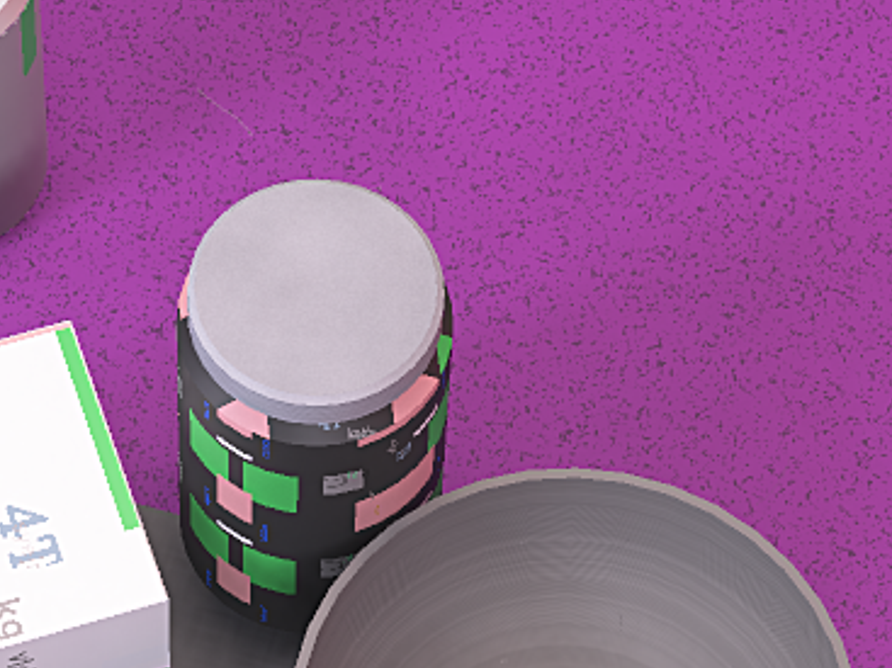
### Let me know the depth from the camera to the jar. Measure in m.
1.71 meters or so.

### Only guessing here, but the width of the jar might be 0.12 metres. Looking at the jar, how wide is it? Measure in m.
Probably around 0.07 meters.

